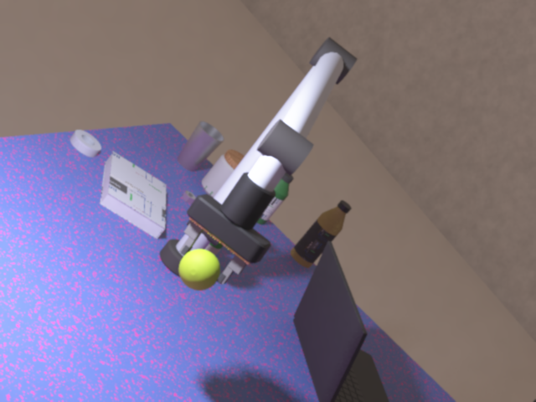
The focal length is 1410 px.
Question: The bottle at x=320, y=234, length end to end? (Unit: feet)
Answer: The longest visible dimension of the bottle at x=320, y=234 is 0.6ft.

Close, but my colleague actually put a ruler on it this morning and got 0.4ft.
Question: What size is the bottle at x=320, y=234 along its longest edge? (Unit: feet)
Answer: Along its longest axis, the bottle at x=320, y=234 measures 0.4ft.

